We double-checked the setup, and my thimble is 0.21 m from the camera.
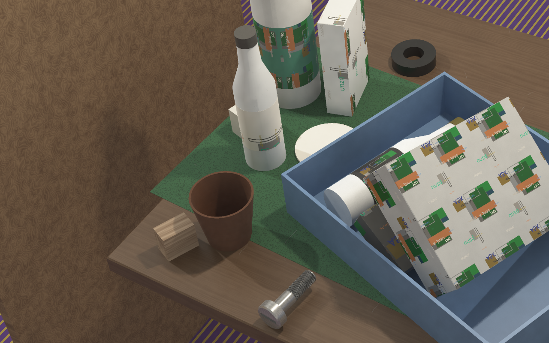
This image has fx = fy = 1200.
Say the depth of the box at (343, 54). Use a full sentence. The box at (343, 54) is at a depth of 1.72 m.
